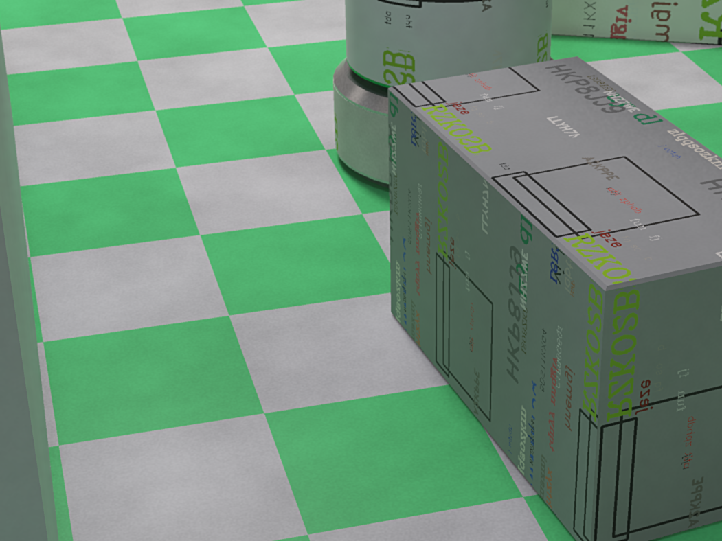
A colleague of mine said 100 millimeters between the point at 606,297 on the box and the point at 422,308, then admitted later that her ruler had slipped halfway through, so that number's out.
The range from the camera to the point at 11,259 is 279 millimeters.
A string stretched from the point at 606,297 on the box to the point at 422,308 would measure 120 millimeters.
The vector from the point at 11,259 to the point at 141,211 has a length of 289 millimeters.
